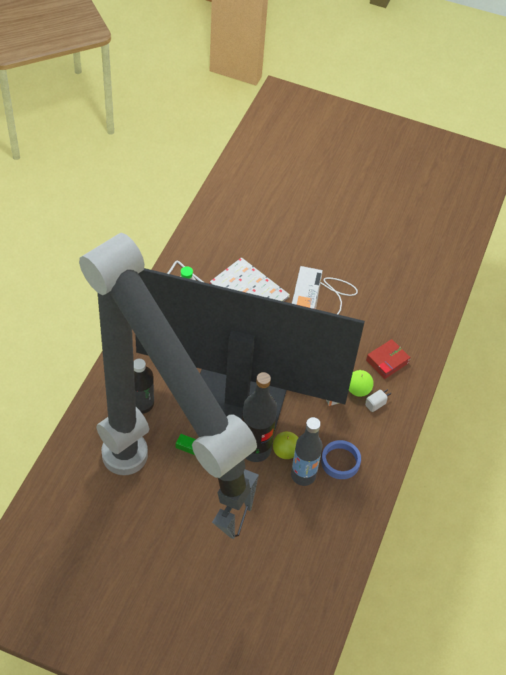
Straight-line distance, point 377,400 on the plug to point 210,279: 0.57 m.
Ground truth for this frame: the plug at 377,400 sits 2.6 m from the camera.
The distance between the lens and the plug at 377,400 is 2.6 m.
